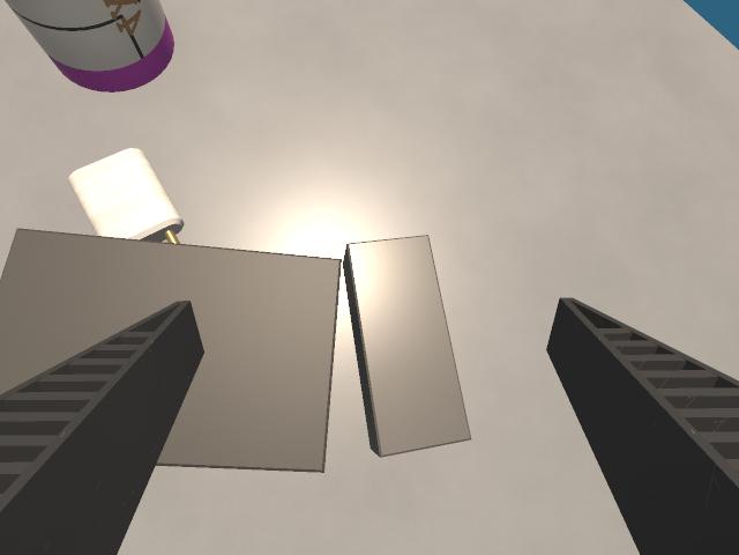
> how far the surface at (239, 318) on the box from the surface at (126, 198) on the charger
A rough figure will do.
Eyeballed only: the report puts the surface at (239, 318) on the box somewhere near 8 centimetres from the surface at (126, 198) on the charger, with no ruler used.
~11 centimetres
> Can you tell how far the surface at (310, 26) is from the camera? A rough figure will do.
~25 centimetres
